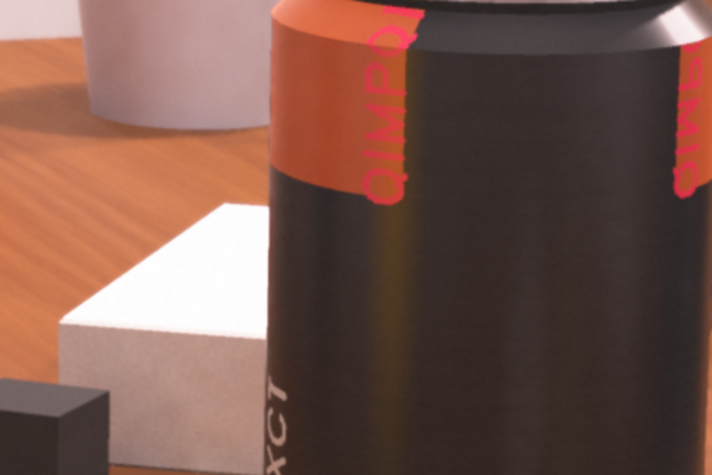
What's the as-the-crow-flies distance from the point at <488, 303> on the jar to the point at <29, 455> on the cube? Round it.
About 16 centimetres.
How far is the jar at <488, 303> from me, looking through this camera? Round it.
About 62 centimetres.
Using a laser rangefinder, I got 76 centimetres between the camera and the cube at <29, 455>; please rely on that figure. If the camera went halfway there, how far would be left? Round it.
38 centimetres.
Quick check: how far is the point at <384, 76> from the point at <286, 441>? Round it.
About 6 centimetres.
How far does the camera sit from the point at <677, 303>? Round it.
About 64 centimetres.
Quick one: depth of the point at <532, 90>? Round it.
About 62 centimetres.
